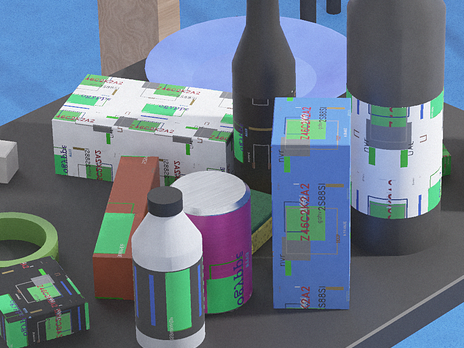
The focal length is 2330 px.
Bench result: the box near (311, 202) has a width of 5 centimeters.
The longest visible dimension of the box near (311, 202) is 14 centimeters.
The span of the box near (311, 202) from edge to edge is 5 centimeters.
